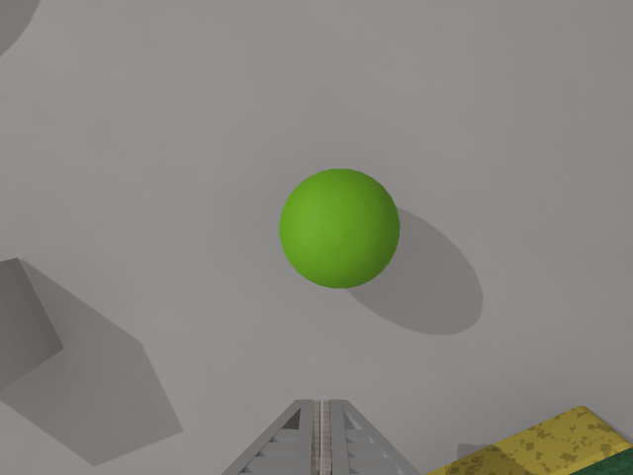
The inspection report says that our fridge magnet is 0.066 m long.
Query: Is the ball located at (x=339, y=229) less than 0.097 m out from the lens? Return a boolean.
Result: false
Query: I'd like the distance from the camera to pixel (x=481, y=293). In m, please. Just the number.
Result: 0.164
